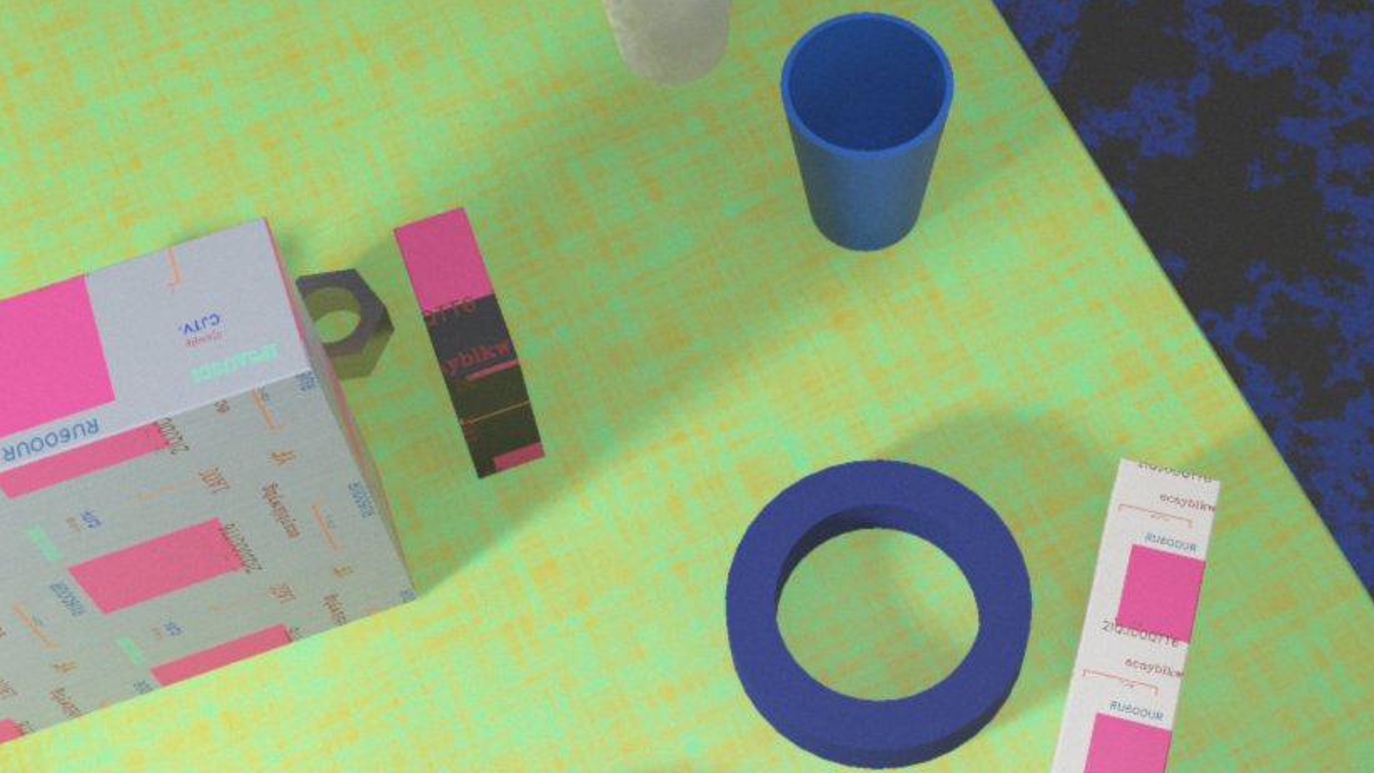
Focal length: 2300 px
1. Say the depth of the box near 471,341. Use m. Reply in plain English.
Estimated at 0.82 metres.
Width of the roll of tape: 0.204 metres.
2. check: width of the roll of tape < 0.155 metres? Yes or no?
No.
